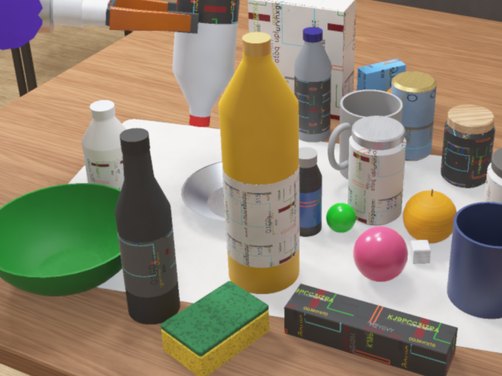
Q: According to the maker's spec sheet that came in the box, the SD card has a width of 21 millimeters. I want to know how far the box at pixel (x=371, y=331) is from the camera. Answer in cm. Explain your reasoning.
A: Real size ≈ 5.7 cm
Endpoints: (361, 356), (377, 305)
Size in pixels = √((377 − 361)² + (356 − 305)²) = 53 px
Focal length ≈ 850 px
Distance = focal length × real size ÷ size in pixels = 850 × 5.7 ÷ 53 = 91.4 cm
